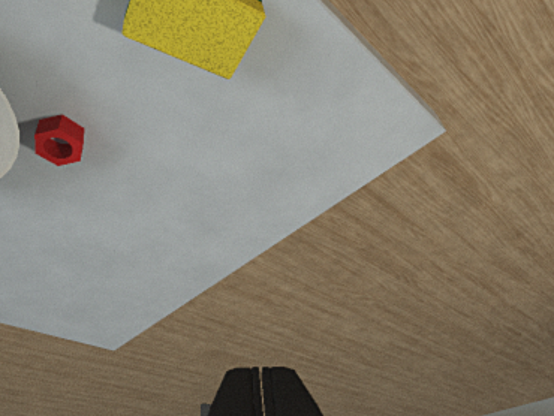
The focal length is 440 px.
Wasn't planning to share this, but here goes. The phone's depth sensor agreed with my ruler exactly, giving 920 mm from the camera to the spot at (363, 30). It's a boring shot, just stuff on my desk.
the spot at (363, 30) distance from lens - 920 mm.
